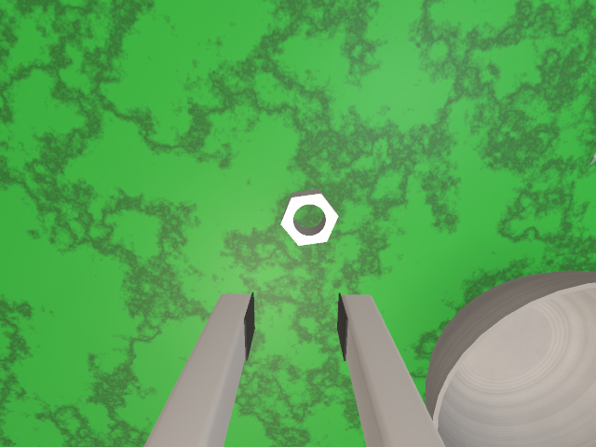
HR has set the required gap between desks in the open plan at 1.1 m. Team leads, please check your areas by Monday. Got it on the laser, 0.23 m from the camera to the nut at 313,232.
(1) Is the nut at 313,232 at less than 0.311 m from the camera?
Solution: yes
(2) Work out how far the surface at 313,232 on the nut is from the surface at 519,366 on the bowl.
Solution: Measured point to point, the surface at 313,232 on the nut and the surface at 519,366 on the bowl are 0.232 m apart.
